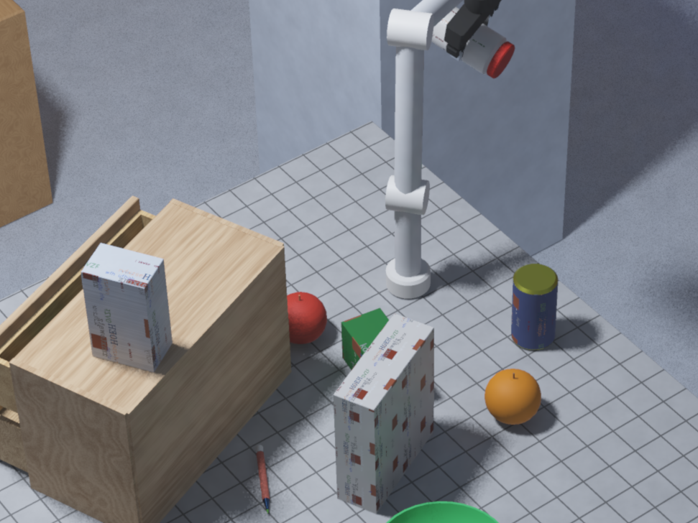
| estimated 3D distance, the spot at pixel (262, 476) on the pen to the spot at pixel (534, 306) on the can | 1.6 feet |
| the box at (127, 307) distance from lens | 9.8 feet |
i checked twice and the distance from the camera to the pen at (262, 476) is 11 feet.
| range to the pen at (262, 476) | 11 feet |
